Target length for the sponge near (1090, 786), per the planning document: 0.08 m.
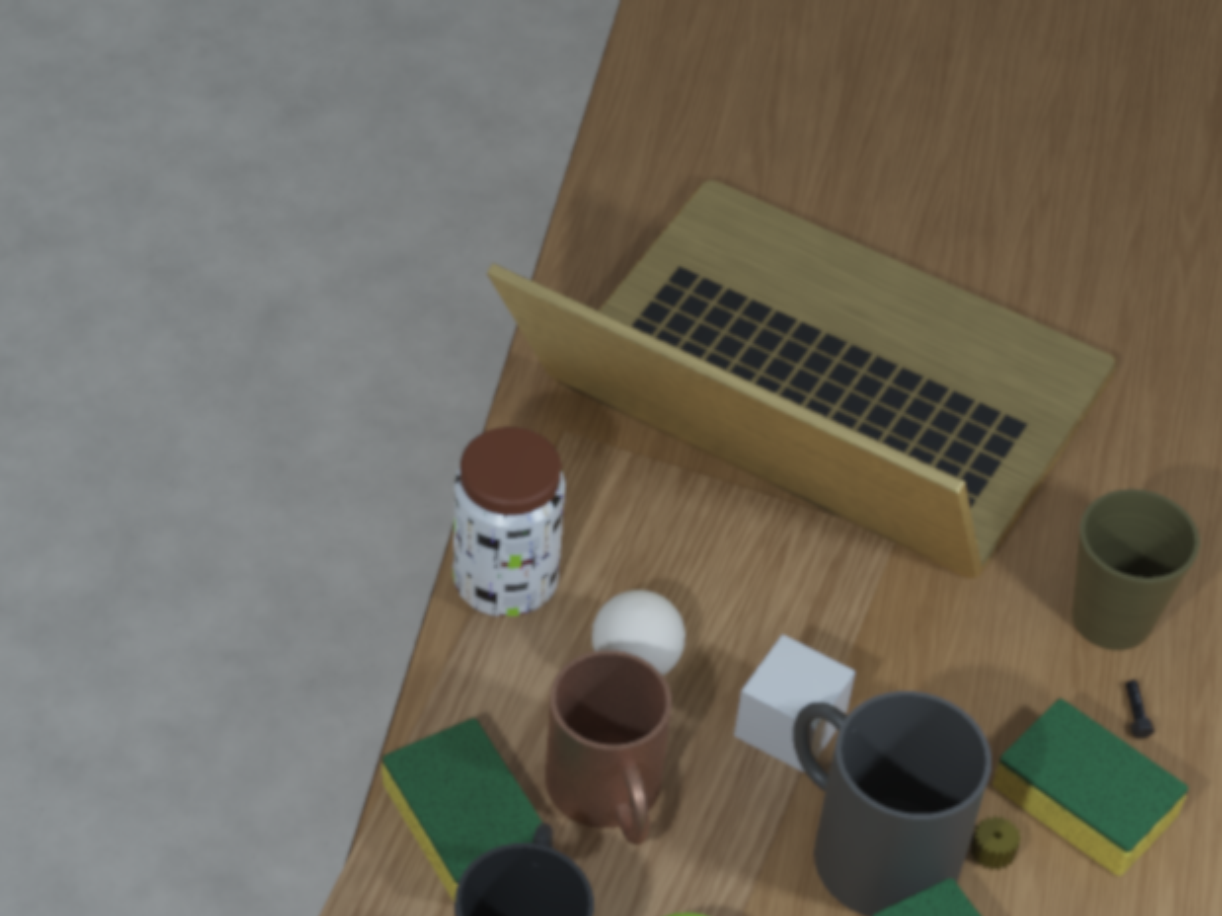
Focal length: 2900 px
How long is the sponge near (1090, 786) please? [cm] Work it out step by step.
Depth ≈ 171.9 cm
Endpoints: (1021, 737), (1158, 834)
Apparent span = √((1158 - 1021)² + (834 - 737)²) = 168 px
True span = depth × apparent span / focal length = 171.9 × 168 / 2900 = 10.0 cm
